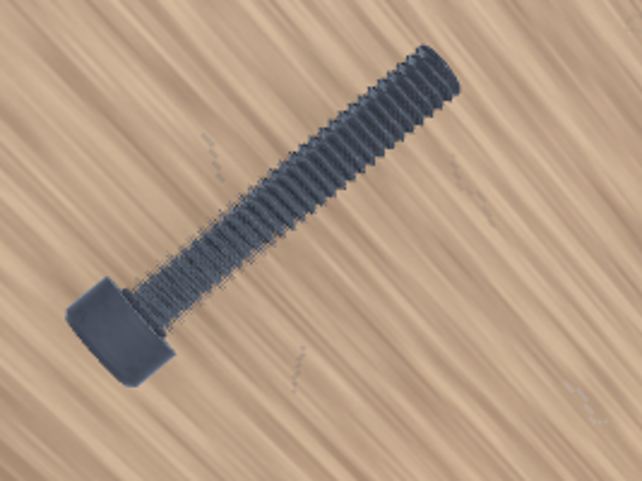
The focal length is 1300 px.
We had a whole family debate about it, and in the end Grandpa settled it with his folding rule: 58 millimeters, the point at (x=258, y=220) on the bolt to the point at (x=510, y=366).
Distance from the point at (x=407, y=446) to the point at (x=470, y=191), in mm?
I get 48 millimeters.
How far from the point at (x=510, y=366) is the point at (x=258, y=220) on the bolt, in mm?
58 millimeters
